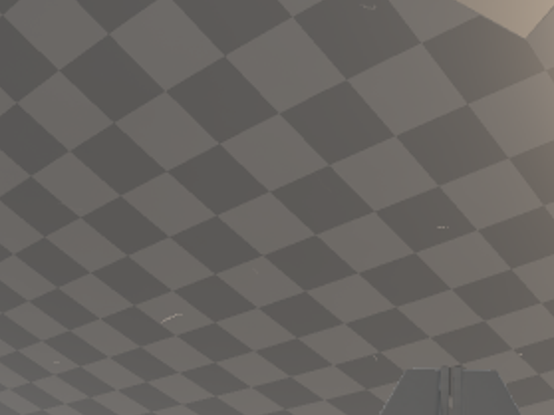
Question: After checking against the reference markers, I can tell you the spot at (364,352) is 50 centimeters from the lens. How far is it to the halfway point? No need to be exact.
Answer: Going by the figure you gave, it's 25 centimeters.

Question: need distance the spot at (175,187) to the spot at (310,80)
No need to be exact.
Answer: Straight line: 11 centimeters.

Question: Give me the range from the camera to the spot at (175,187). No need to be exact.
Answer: The depth is 41 centimeters.

